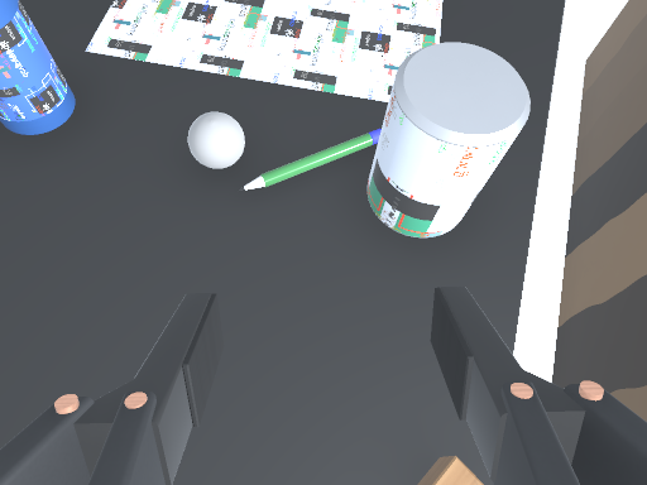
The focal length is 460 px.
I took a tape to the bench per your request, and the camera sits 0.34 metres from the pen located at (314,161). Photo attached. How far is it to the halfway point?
0.17 metres
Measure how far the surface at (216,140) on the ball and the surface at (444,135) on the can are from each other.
0.155 metres
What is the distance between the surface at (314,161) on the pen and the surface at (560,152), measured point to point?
1.114 metres
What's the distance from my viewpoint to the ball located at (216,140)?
0.311 metres
